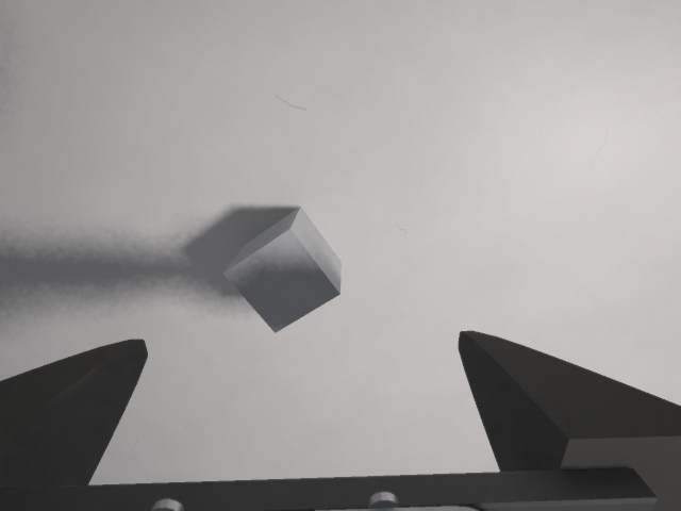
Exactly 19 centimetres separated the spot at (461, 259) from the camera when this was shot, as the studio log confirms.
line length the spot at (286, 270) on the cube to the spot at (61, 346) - 16 centimetres
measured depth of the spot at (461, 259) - 19 centimetres
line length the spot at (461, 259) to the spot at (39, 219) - 22 centimetres
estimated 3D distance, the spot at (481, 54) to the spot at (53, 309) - 26 centimetres
